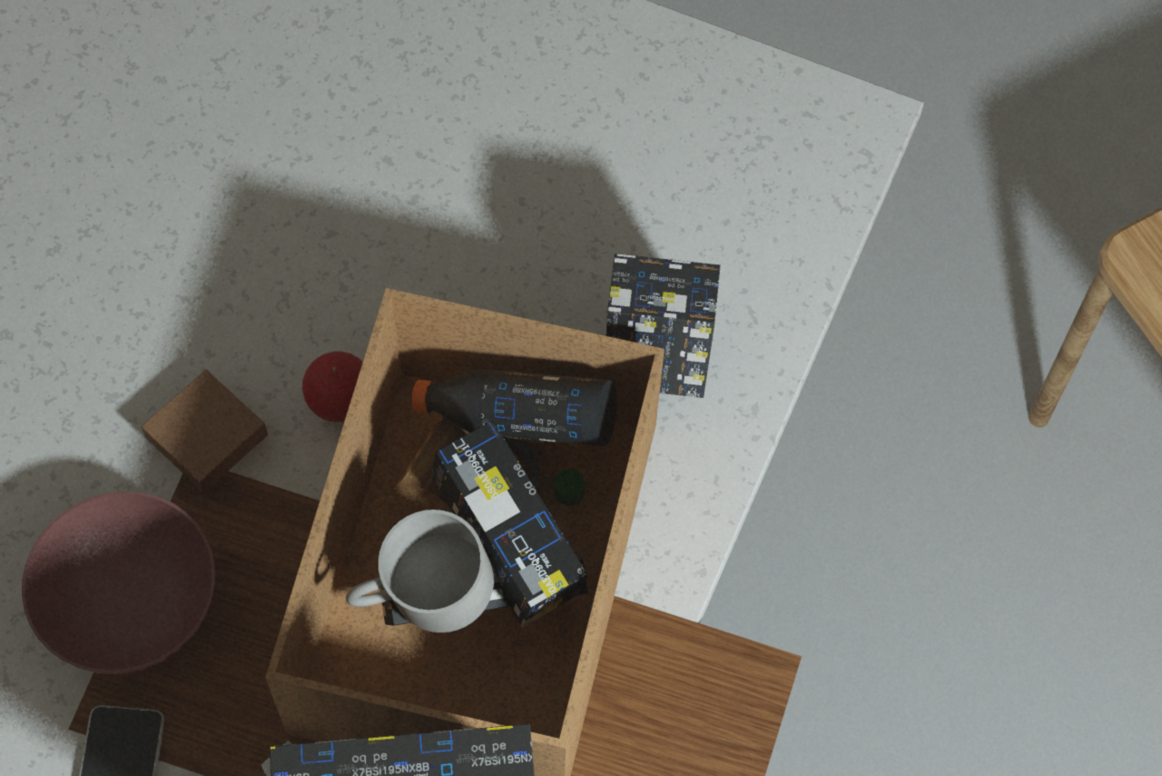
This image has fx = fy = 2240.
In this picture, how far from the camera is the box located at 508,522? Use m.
Looks like 1.95 m.
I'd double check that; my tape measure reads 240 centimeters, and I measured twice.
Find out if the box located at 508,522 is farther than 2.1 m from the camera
yes
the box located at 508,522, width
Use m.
0.08 m wide.
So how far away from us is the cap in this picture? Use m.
It's 2.6 m away.
